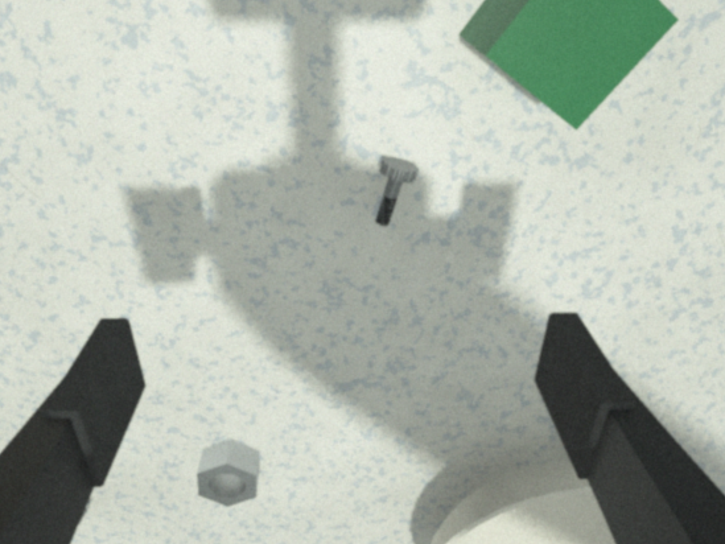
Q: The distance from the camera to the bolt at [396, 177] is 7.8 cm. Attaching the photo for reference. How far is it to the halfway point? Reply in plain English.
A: It works out to 3.9 cm.
